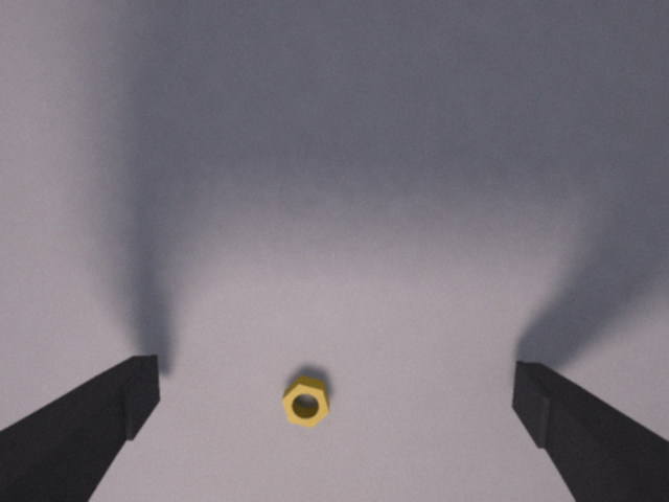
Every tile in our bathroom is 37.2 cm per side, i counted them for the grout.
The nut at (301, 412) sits 16 cm from the camera.
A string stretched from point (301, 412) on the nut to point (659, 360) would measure 11.1 cm.
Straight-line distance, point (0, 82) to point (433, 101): 12.4 cm.
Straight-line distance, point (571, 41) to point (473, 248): 6.3 cm.
